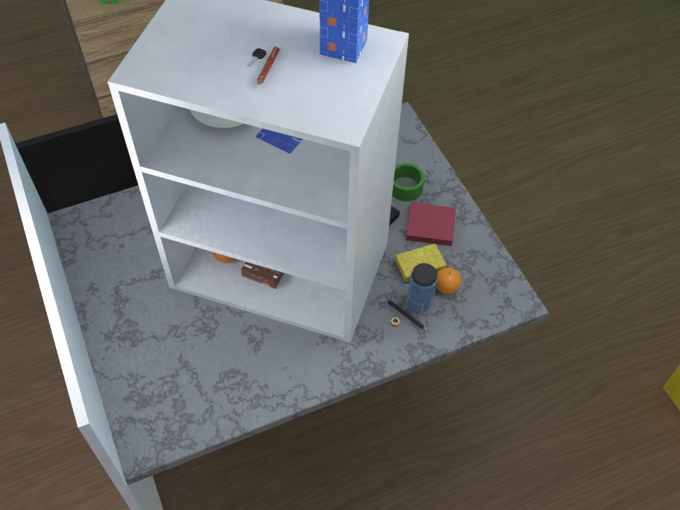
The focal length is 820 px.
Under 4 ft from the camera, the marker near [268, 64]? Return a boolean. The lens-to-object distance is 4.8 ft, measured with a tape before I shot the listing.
False.
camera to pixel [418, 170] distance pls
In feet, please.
Around 7.1 ft.
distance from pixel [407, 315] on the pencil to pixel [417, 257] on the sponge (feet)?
Around 0.5 ft.
